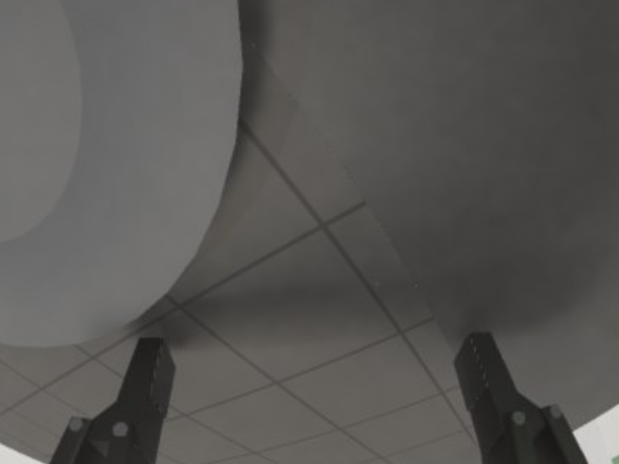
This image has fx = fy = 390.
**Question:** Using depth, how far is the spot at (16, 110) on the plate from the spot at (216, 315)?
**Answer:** 3.5 in

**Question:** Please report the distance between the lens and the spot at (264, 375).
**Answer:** 5.7 in

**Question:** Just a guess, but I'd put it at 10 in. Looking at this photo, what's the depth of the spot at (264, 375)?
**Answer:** 5.7 in

